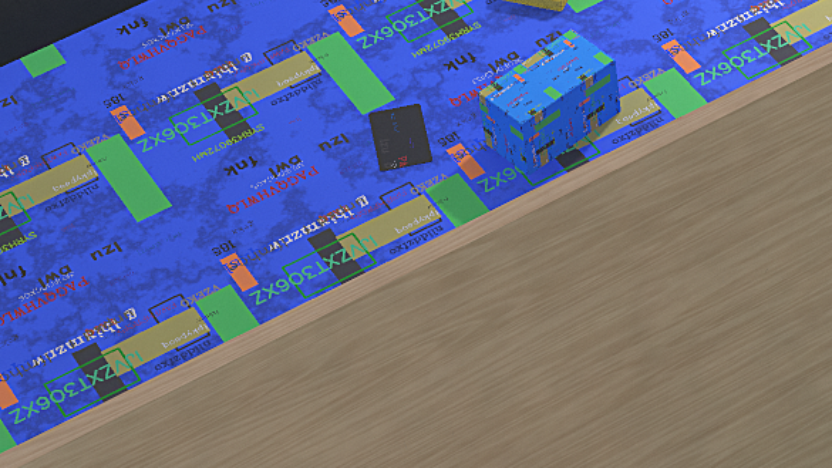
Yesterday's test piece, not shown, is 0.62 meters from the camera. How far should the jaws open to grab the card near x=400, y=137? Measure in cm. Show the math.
Distance from the camera ≈ 316.9 cm
Edge pixels: (374, 142), (425, 132)
Size in the image = √((425 - 374)² + (142 - 132)²) = 52 px
Focal length ≈ 3140 px
Physical size = distance from the camera × size in the image / focal length = 316.9 × 52 / 3140 = 5.2 cm
